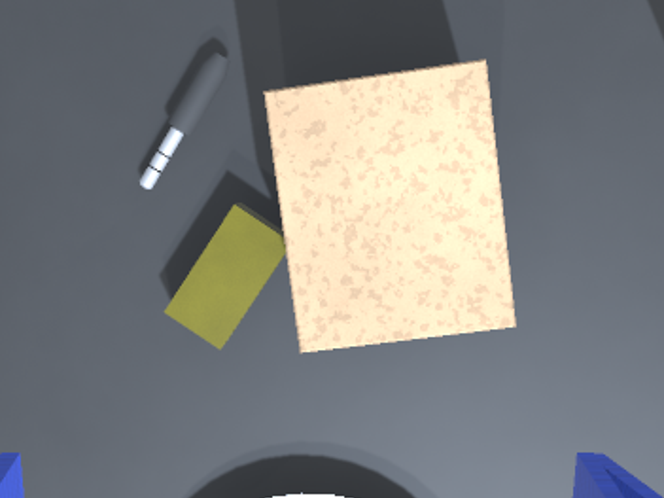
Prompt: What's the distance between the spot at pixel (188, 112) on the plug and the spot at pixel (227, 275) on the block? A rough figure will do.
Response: 7 centimeters.

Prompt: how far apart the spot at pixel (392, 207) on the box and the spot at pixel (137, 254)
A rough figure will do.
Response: 15 centimeters.

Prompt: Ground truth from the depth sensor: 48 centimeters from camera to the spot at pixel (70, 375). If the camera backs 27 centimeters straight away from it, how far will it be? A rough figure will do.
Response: 75 centimeters.

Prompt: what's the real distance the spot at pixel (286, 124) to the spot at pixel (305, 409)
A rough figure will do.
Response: 16 centimeters.

